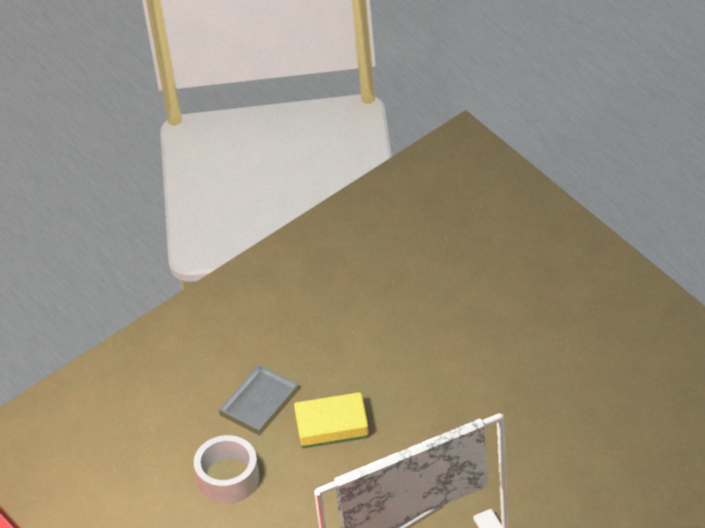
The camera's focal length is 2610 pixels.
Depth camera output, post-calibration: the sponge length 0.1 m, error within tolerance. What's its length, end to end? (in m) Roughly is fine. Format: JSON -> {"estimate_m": 0.1}
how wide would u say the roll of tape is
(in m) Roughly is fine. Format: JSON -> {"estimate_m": 0.1}
